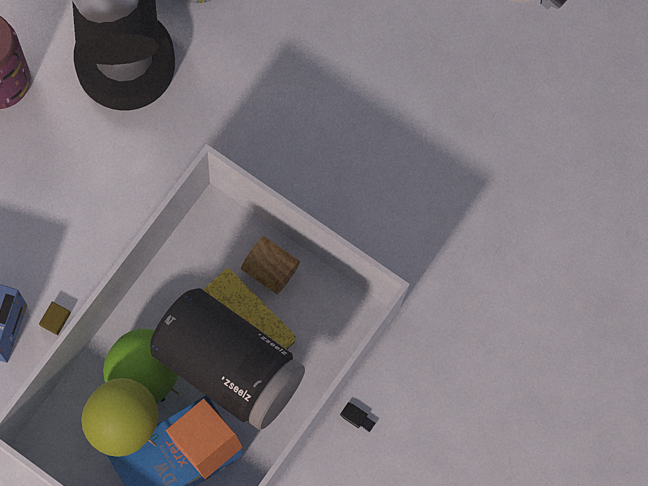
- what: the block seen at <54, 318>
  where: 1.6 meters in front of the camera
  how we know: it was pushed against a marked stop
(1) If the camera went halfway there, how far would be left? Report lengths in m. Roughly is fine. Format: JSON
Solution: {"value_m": 0.8}
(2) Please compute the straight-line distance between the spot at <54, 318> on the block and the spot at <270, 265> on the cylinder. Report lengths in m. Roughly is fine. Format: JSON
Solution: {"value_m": 0.2}
